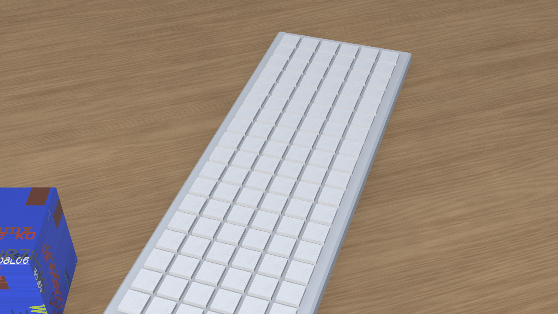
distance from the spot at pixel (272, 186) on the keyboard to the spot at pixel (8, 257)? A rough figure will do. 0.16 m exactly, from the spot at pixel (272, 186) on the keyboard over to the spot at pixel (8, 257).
I get 0.16 m.

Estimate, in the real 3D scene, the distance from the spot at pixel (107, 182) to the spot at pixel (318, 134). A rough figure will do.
I get 0.14 m.

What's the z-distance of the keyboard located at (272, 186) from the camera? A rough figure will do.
Depth: 0.47 m.

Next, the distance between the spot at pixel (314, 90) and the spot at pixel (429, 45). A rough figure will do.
0.12 m

